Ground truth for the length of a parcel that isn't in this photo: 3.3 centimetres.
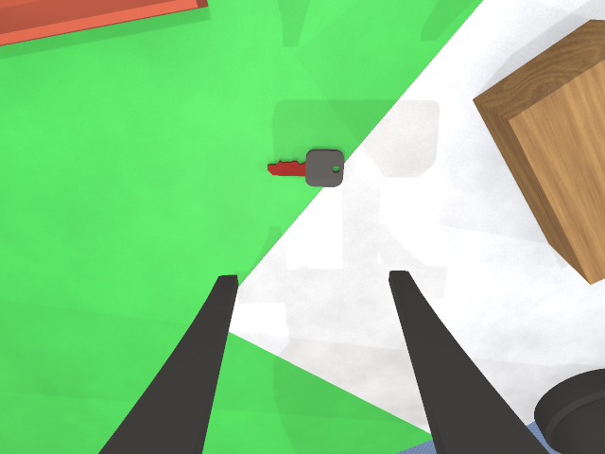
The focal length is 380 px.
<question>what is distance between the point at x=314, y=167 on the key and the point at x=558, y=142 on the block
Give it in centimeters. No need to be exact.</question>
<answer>11</answer>
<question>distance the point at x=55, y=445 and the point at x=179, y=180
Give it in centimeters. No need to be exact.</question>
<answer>30</answer>
